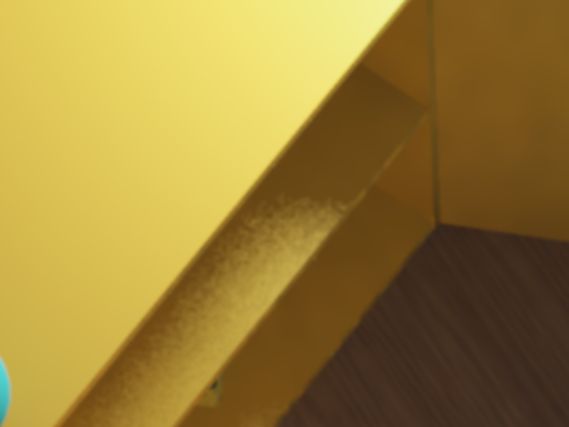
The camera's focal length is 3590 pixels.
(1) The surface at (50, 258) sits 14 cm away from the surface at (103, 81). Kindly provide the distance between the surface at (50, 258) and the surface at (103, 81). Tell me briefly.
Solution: I get 14 cm.
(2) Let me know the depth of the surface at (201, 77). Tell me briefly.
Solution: Depth: 257 cm.
